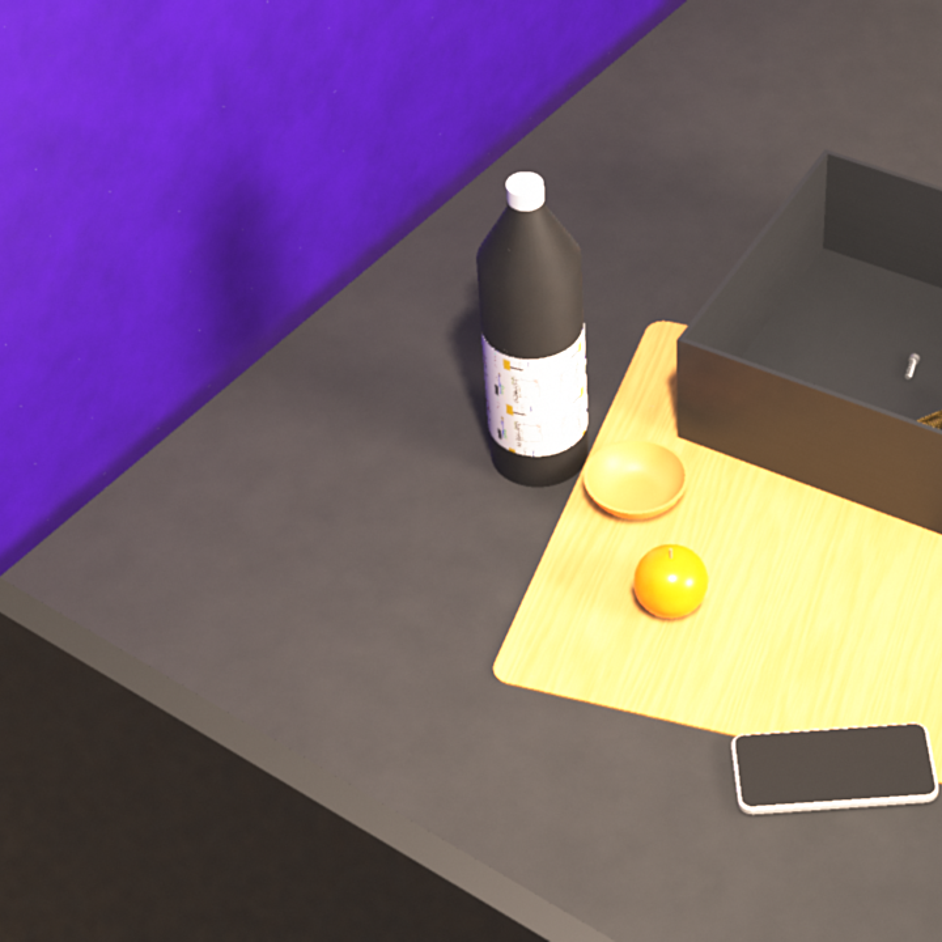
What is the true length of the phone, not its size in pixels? Around 0.16 m.
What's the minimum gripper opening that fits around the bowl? Around 0.09 m.
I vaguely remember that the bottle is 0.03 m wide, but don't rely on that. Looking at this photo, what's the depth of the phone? Around 2.13 m.
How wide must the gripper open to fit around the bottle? Around 0.09 m.
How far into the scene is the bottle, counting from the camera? Around 2.24 m.
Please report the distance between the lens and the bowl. Around 2.37 m.
